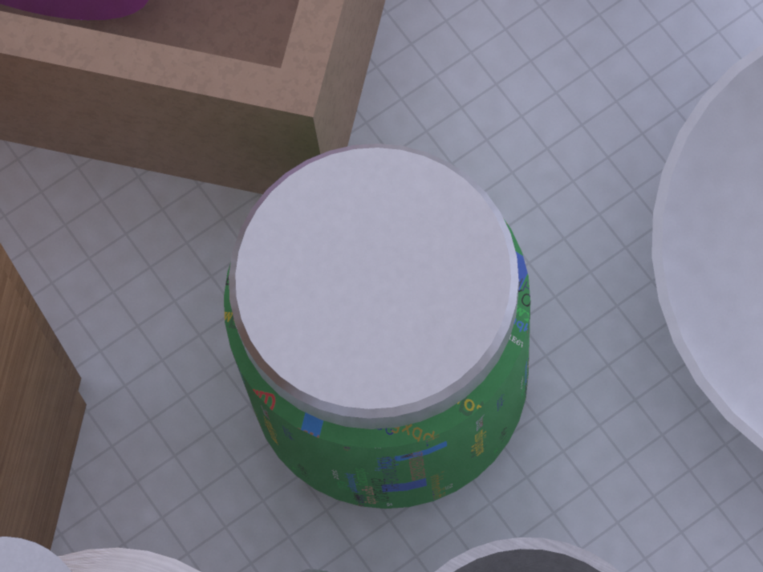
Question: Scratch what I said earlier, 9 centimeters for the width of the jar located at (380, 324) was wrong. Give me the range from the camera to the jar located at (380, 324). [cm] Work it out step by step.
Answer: Physical span ≈ 8.3 cm
Opposite edges: (225, 326), (529, 326)
Apparent span = 529 - 225 = 304 px
Focal length ≈ 2420 px
Depth = focal length * physical span / apparent span = 2420 * 8.3 / 304 = 66.1 cm
